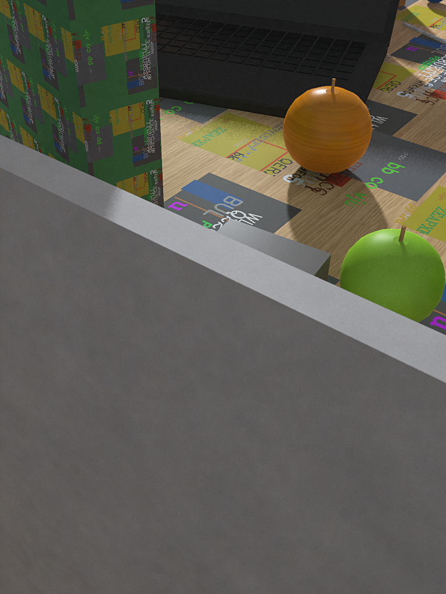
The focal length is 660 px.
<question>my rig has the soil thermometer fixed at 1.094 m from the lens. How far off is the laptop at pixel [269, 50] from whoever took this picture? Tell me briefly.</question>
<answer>Depth: 0.731 m.</answer>
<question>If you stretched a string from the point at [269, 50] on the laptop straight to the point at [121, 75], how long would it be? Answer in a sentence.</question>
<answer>It's about 0.38 m.</answer>
